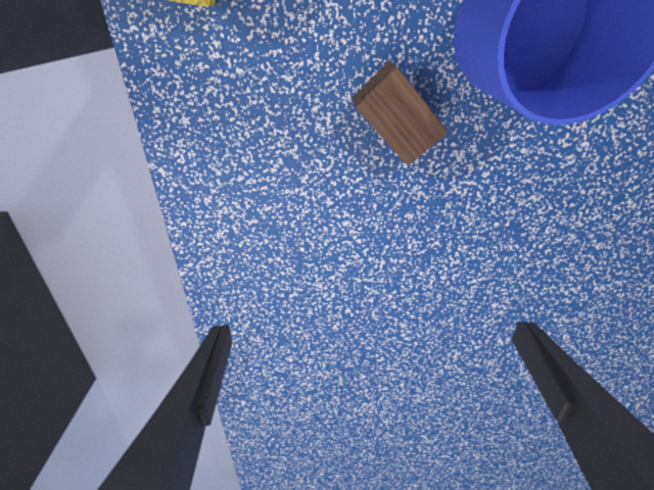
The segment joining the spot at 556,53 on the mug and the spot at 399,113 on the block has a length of 12.3 cm.
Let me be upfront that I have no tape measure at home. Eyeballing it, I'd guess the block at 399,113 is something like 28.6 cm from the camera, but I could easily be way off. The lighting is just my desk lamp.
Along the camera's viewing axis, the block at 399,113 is 26.4 cm out.
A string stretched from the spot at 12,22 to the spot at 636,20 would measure 47.7 cm.
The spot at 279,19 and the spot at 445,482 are 68 cm apart.
